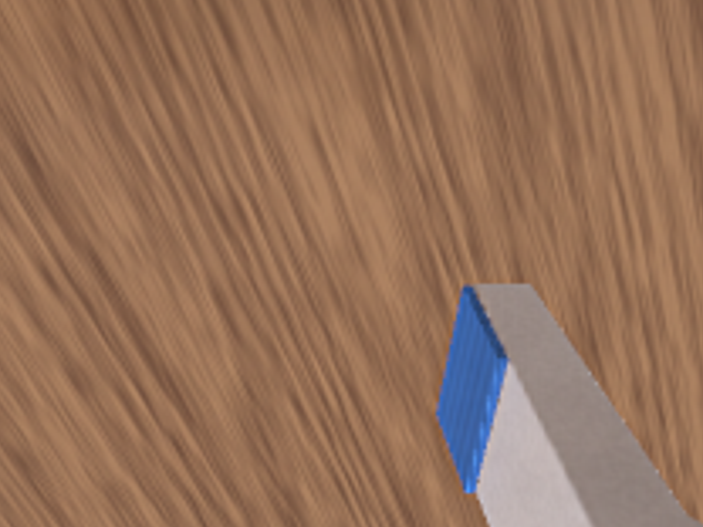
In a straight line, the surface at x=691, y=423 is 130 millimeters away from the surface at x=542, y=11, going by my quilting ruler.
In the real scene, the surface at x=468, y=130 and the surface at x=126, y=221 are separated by 77 millimeters, point to point.
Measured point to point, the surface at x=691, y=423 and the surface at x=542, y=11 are 130 millimeters apart.
